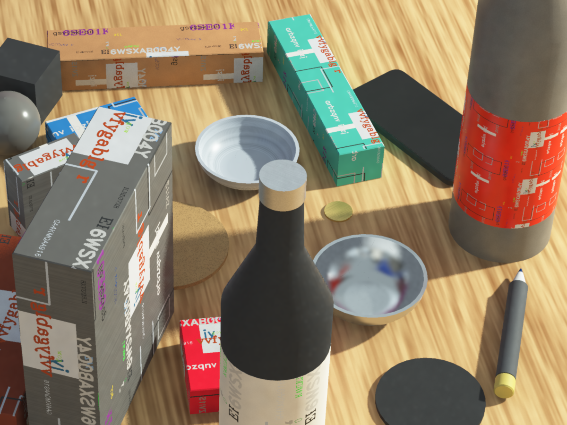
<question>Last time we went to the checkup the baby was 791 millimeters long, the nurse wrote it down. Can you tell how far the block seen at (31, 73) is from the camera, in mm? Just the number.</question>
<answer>1576</answer>
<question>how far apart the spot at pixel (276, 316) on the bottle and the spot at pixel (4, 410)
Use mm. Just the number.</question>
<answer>264</answer>
